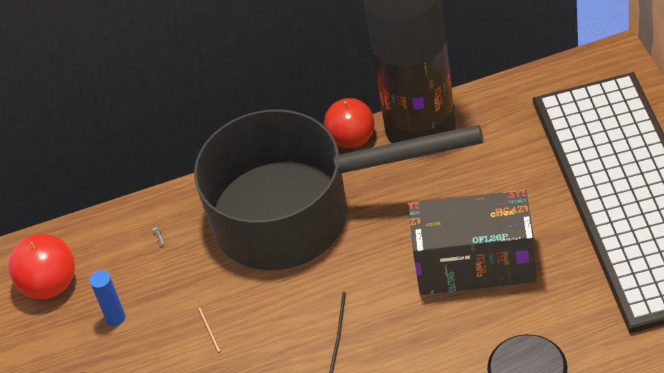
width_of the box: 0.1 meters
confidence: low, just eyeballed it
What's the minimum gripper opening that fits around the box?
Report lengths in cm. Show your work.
Distance ≈ 180.4 cm
Endpoints: (413, 249), (533, 235)
Size in the image = √((533 − 413)² + (249 − 235)²) = 121 px
Focal length ≈ 1650 px
Physical size = distance × size in the image ÷ focal length = 180.4 × 121 ÷ 1650 = 13.2 cm
